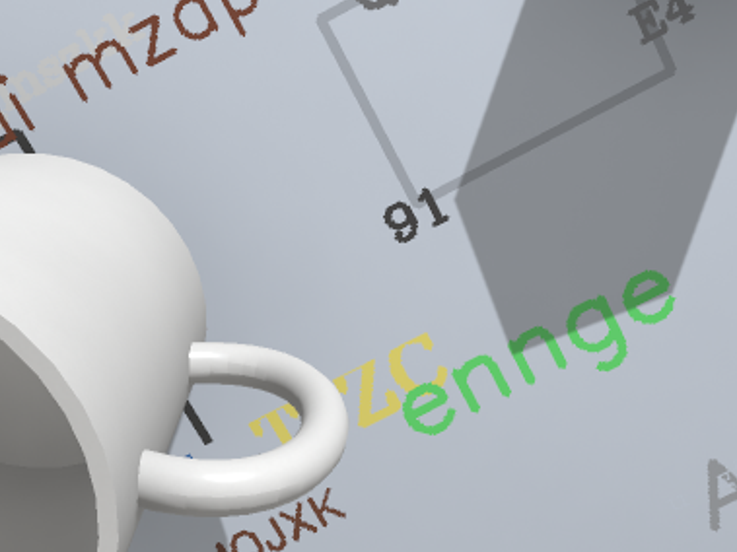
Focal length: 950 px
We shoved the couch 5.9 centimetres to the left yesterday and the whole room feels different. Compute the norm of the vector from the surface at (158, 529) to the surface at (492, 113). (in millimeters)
146 mm
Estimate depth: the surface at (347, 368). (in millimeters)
258 mm
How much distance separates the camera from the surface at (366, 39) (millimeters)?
237 mm
